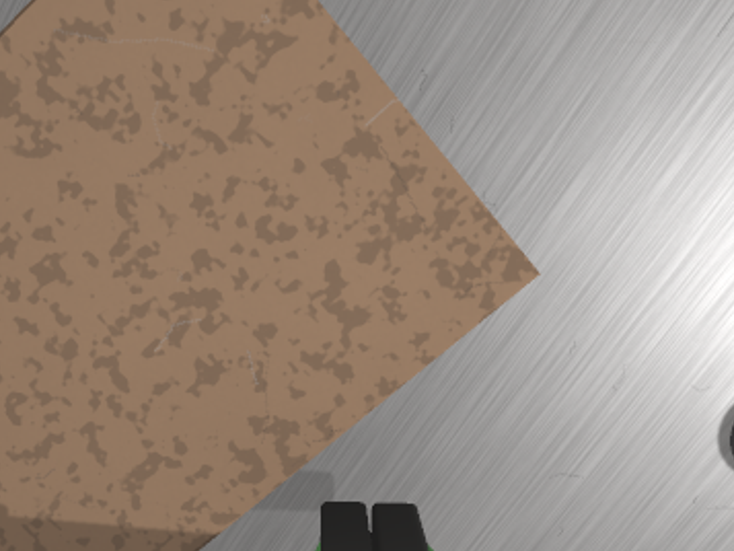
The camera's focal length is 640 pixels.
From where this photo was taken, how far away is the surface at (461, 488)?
12.6 centimeters
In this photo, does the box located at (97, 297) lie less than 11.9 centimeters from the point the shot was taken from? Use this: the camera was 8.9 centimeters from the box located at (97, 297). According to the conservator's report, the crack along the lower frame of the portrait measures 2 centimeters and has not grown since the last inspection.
yes
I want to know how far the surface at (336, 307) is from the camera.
9.2 centimeters
